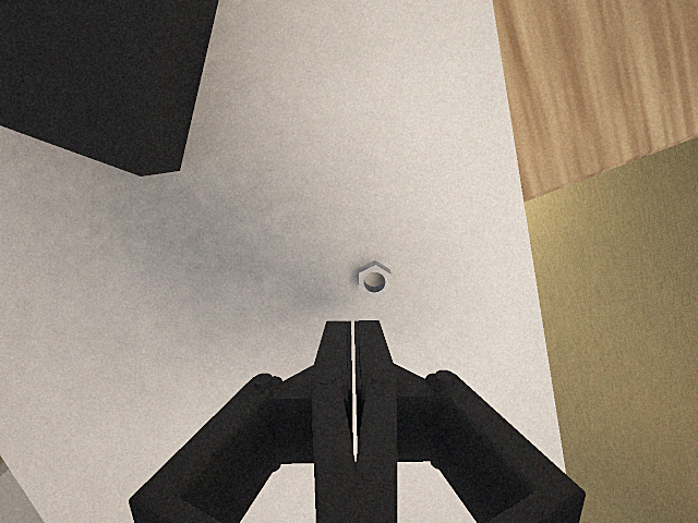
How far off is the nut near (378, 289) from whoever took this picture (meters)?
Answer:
approx. 0.159 m
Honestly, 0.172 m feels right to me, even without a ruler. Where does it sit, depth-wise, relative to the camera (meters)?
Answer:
approx. 0.159 m
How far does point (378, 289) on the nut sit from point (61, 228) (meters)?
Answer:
approx. 0.135 m
